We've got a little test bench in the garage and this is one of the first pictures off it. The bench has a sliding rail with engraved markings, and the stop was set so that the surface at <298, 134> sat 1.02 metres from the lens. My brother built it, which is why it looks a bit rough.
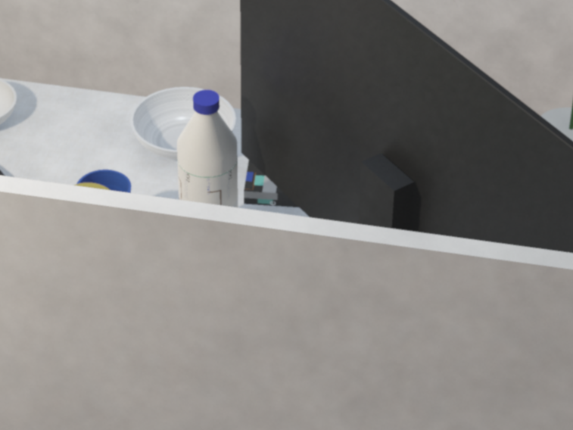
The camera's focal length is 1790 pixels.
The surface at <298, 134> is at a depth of 1.02 metres.
